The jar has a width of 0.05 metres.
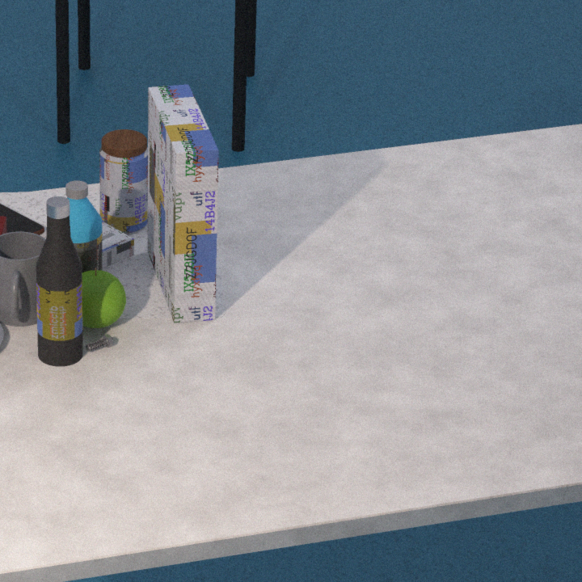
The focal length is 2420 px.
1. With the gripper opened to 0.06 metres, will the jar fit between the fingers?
yes
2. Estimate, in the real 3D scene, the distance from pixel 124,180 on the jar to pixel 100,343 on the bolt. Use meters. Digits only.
0.24
